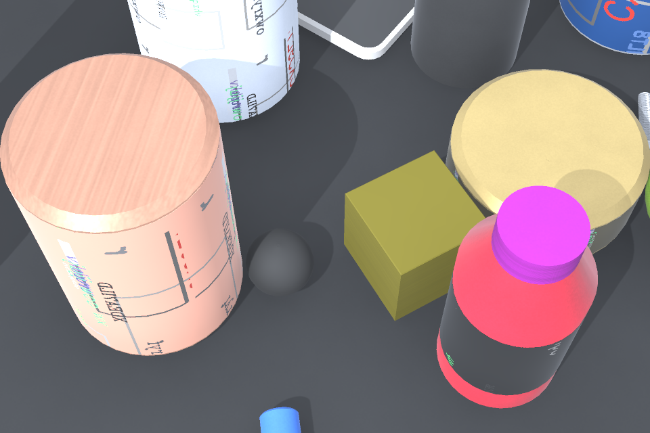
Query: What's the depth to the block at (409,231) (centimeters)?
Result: Seen from the camera, the block at (409,231) lies at a depth of 38.4 centimetres.
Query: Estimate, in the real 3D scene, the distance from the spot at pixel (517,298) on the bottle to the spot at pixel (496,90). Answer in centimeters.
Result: The distance from the spot at pixel (517,298) on the bottle to the spot at pixel (496,90) is 13.4 centimetres.
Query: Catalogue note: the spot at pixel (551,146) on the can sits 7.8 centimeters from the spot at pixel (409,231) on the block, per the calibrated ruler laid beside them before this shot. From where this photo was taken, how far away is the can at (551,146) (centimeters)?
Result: The distance from the camera to the can at (551,146) is 41.3 centimetres.
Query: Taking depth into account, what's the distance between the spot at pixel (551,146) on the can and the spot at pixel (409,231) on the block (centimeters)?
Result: Taking depth into account, the spot at pixel (551,146) on the can and the spot at pixel (409,231) on the block are 7.8 centimetres apart.
